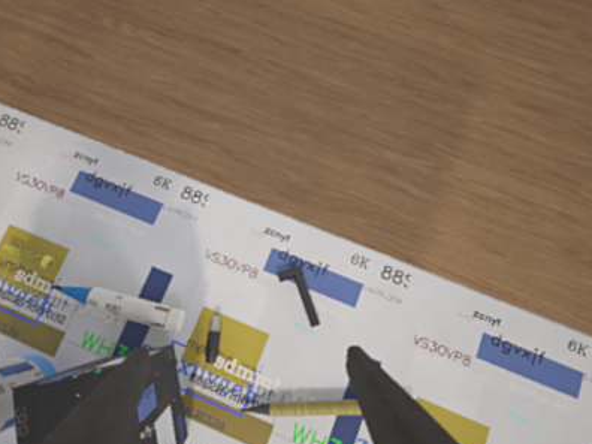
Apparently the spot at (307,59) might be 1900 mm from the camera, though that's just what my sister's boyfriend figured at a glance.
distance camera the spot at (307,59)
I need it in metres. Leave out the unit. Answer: 1.381
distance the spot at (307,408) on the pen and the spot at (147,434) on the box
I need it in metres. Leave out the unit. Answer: 0.115
